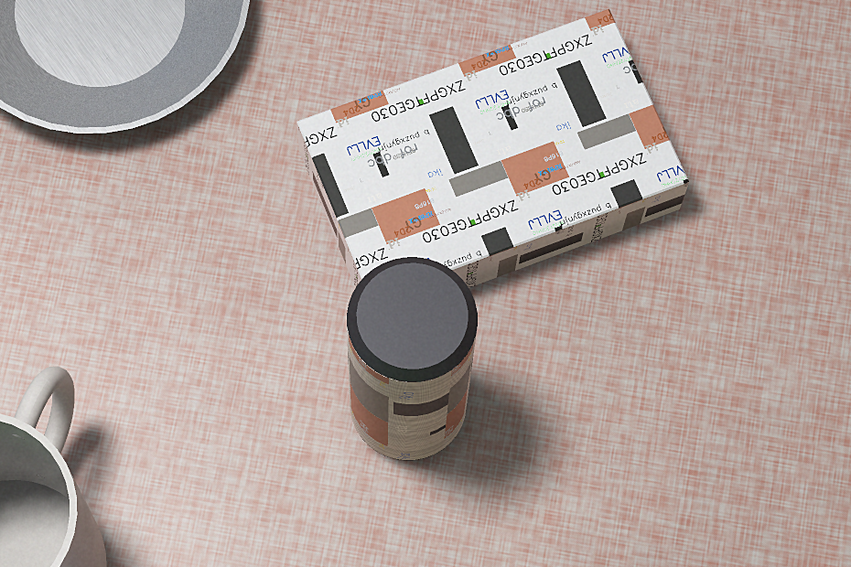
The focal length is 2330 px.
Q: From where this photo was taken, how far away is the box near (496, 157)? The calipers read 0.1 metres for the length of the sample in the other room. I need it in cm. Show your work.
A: Real size ~ 15.8 cm
Edge pixels: (329, 223), (654, 106)
Apparent size = sqrt((654 - 329)**2 + (223 - 106)**2) = 345 px
Distance from the camera = focal length * real size / apparent size = 2330 * 15.8 / 345 = 106.7 cm
